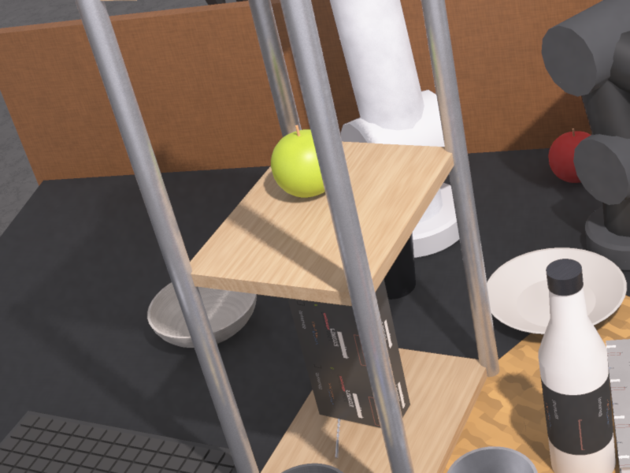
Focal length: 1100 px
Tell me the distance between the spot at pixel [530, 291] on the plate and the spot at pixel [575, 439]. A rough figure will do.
30 cm

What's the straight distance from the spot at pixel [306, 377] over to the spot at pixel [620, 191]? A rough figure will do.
41 cm

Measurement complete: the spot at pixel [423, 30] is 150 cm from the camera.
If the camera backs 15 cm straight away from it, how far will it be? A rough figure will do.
165 cm

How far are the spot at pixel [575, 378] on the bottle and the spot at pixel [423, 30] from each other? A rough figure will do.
67 cm

